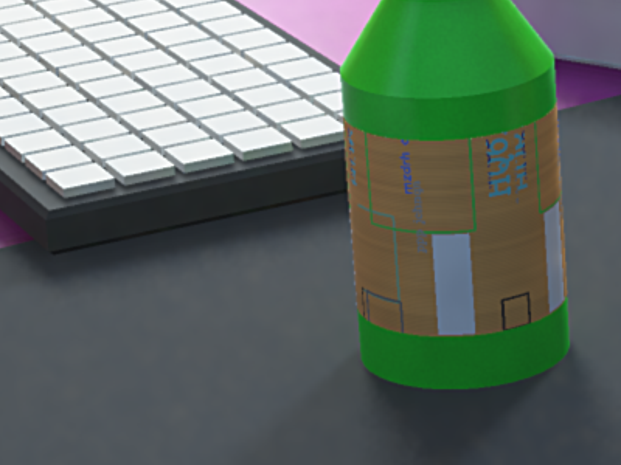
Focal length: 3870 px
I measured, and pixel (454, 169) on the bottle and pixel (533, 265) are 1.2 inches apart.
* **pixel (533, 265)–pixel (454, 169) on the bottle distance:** 1.2 inches.
